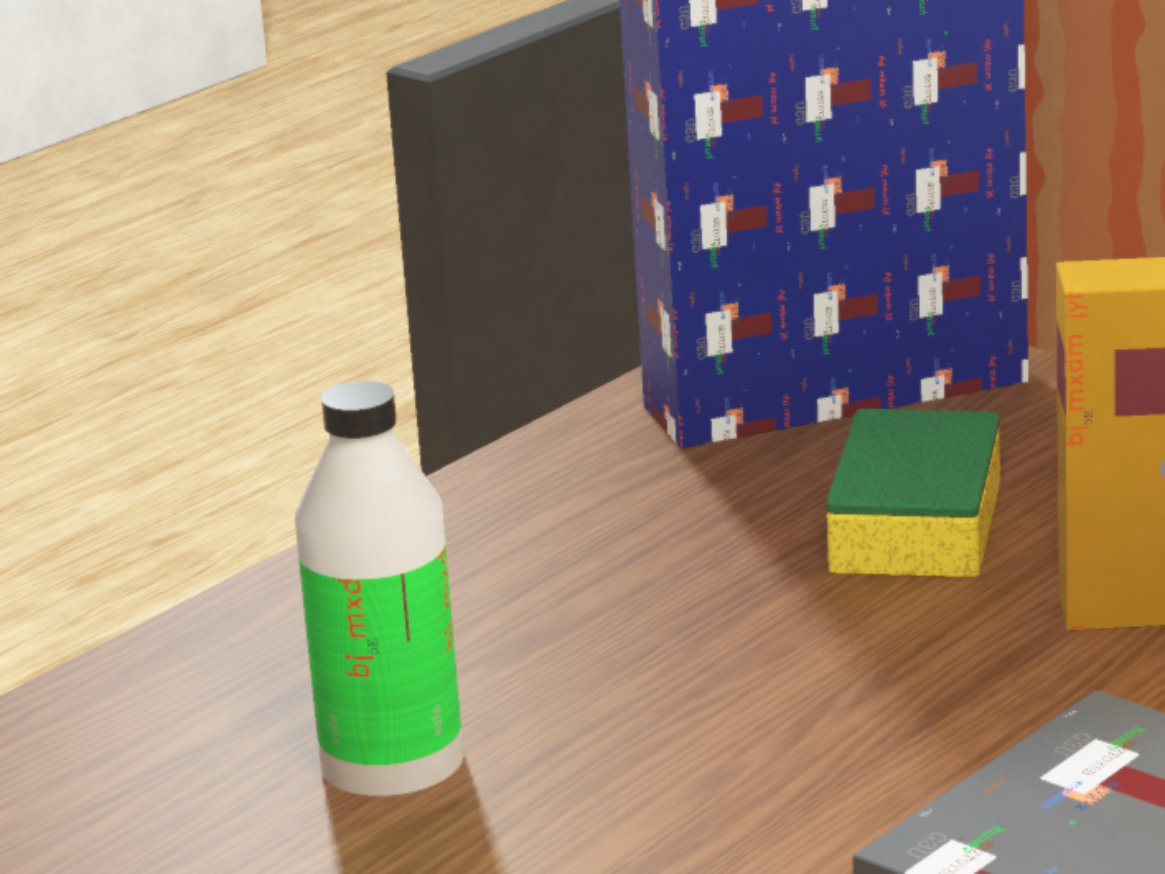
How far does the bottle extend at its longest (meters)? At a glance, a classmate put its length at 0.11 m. Roughly 0.18 m at its longest.
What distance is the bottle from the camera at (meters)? Depth: 1.48 m.
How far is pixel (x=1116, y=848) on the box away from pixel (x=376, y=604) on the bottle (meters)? Approximately 0.33 m.
